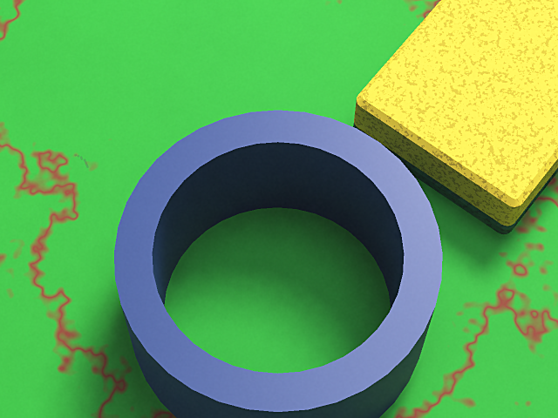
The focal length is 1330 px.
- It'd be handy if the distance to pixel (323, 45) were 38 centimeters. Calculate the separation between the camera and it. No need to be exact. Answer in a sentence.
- The range from the camera to pixel (323, 45) is 49 centimeters.
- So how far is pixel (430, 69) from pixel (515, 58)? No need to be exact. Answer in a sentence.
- The distance from pixel (430, 69) to pixel (515, 58) is 3 centimeters.
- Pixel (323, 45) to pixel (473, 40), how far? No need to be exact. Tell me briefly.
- Straight-line distance, pixel (323, 45) to pixel (473, 40): 6 centimeters.
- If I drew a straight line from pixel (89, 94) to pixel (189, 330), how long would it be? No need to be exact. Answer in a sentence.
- Measured point to point, pixel (89, 94) and pixel (189, 330) are 10 centimeters apart.
